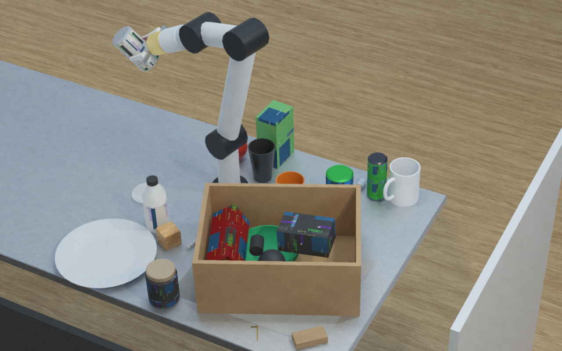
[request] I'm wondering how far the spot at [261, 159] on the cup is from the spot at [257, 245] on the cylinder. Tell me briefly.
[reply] Just about 0.41 metres.
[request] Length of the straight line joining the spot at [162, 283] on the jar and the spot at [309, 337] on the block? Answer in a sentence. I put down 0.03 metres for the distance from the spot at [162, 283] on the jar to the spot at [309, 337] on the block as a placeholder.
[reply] I'd say 0.38 metres.
